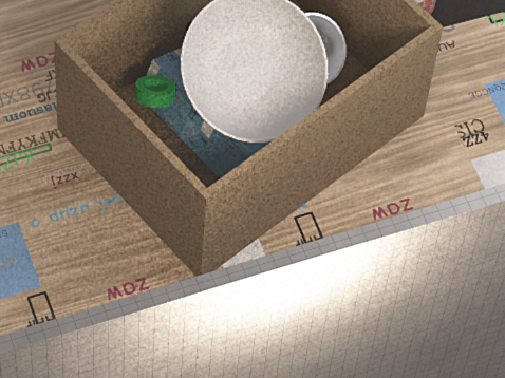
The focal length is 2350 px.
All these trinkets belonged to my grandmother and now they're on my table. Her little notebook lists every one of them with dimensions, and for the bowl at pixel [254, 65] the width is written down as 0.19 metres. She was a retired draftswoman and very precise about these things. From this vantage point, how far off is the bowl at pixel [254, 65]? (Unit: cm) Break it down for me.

True size ≈ 19.0 cm (from the question)
Opposite edges: (193, 106), (311, 21)
Size in pixels = √((311 − 193)² + (106 − 21)²) = 145 px
Depth = focal length × true size / size in pixels = 2350 × 19.0 / 145 = 307.9 cm
